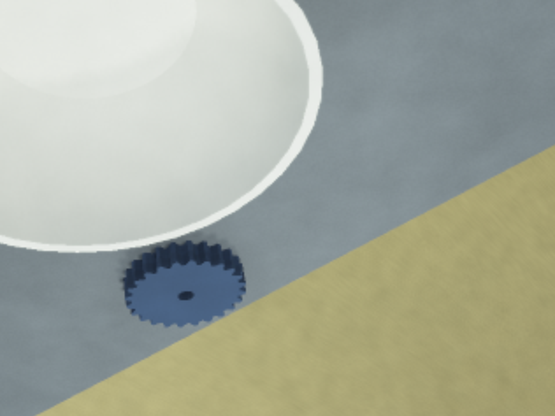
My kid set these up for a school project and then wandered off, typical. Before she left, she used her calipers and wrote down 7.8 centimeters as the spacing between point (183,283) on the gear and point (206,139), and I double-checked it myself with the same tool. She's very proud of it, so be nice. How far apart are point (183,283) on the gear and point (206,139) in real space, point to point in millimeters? 78
